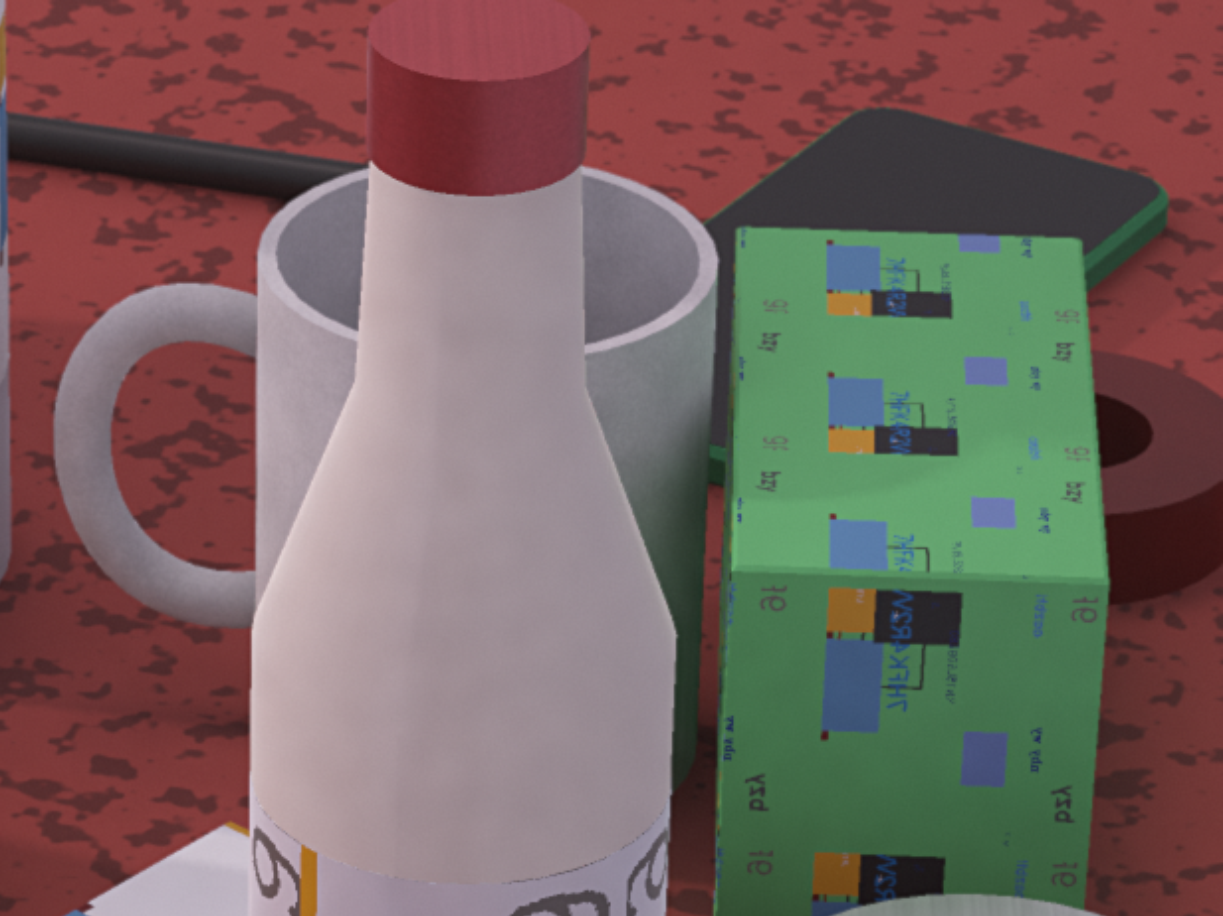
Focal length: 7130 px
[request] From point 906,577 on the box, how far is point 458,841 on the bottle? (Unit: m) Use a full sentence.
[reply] The direct distance between point 906,577 on the box and point 458,841 on the bottle works out to 0.185m.
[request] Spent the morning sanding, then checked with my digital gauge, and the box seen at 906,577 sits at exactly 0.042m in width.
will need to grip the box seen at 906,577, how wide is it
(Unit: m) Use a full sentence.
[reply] In reality, the box seen at 906,577 is 0.042m wide.
